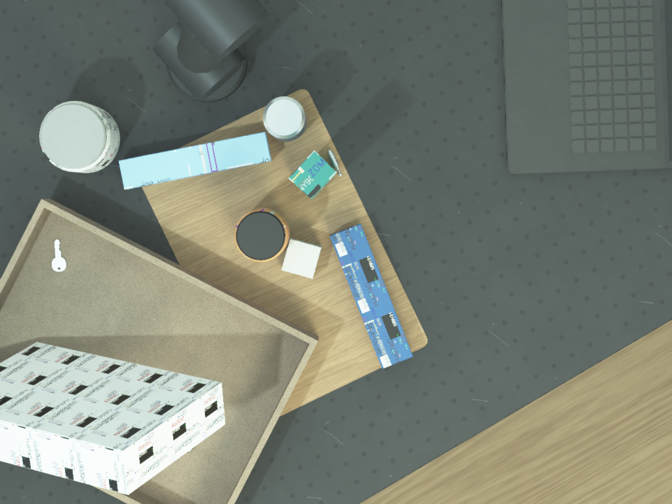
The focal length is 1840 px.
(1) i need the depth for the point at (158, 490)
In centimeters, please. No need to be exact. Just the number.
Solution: 244
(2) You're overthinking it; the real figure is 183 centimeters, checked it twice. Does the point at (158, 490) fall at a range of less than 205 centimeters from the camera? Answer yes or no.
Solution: yes
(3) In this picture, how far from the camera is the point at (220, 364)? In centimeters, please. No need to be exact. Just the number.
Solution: 183
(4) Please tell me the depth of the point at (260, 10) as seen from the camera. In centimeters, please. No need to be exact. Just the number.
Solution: 152
